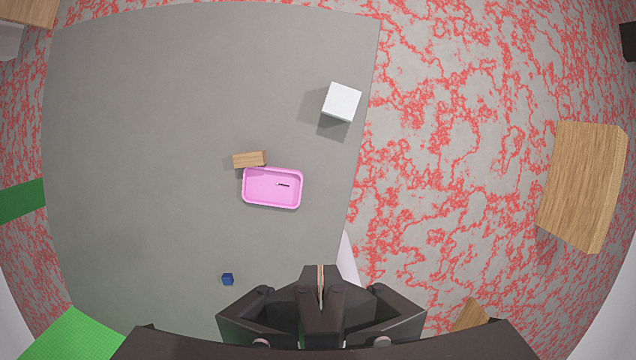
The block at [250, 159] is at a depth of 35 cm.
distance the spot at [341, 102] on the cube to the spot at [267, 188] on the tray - 17 cm
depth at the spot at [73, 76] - 33 cm
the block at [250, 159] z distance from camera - 35 cm
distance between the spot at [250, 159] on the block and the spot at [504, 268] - 156 cm
